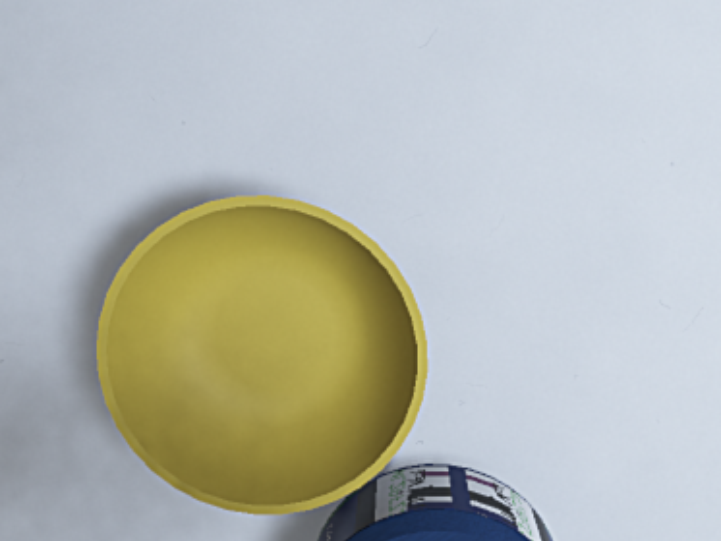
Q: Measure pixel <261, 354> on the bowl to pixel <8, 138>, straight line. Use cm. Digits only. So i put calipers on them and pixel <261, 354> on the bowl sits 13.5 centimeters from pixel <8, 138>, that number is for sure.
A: 13.5
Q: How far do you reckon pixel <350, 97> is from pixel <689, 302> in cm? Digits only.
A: 16
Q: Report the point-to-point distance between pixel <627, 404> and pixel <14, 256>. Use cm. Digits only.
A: 26.2
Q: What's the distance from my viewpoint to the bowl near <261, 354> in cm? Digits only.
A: 30.3
